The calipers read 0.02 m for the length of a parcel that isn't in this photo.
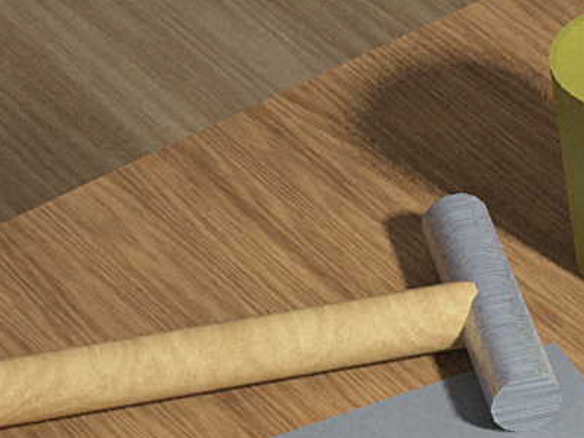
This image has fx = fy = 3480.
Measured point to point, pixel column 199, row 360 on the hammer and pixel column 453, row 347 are 0.1 m apart.
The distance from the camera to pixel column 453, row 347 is 1.3 m.
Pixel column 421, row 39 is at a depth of 1.47 m.
